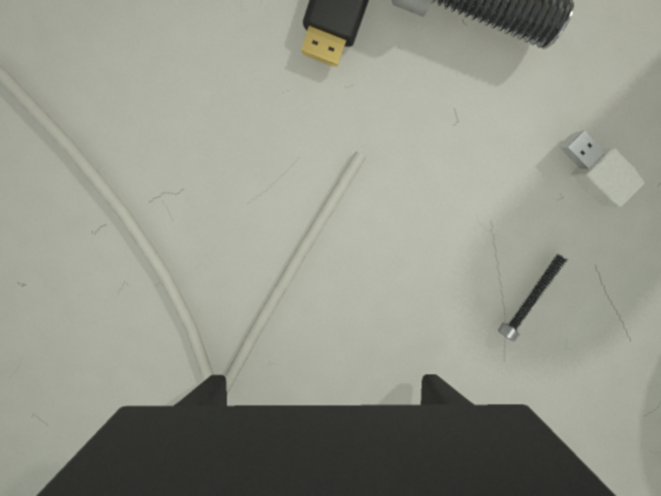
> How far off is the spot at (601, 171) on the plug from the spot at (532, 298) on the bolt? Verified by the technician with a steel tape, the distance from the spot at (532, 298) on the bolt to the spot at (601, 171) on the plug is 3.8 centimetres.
3.8 centimetres
